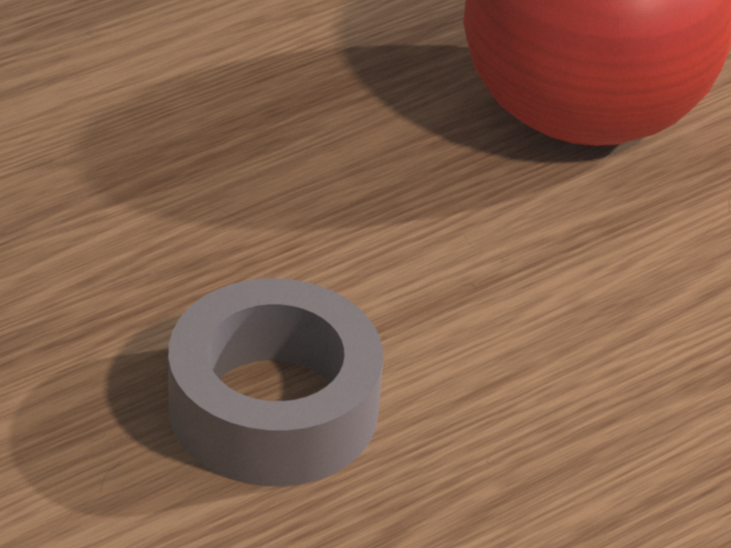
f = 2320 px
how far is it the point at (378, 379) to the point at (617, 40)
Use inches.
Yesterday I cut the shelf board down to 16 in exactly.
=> 4.5
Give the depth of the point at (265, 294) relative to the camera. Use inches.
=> 21.8
